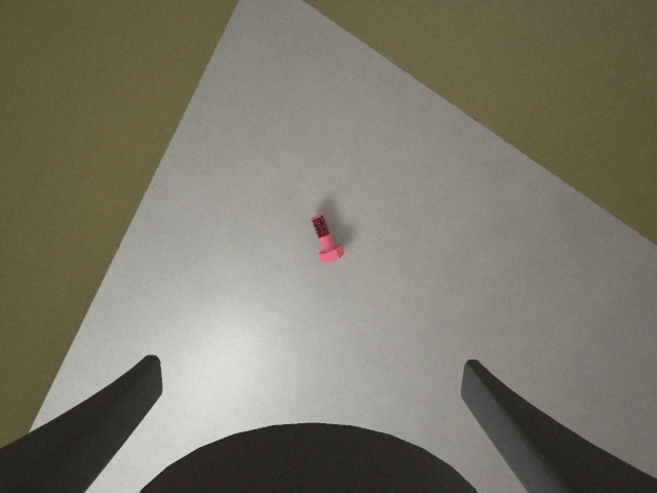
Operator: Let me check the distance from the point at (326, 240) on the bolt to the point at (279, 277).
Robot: 3.1 inches
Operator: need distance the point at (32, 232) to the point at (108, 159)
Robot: 16.5 inches
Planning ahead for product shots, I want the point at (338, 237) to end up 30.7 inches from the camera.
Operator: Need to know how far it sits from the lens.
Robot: 14 inches
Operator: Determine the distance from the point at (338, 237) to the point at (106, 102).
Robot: 44.7 inches
